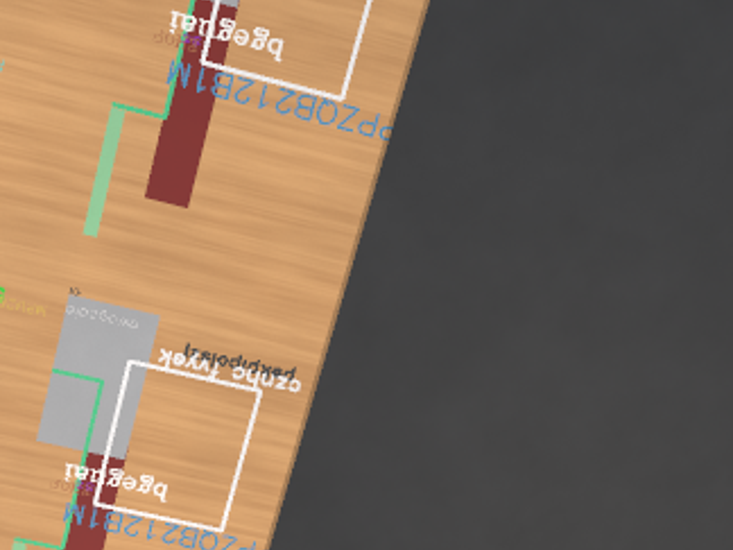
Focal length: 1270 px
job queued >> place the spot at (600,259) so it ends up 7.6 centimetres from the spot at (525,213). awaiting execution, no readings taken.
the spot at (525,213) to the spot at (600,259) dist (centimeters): 8.6
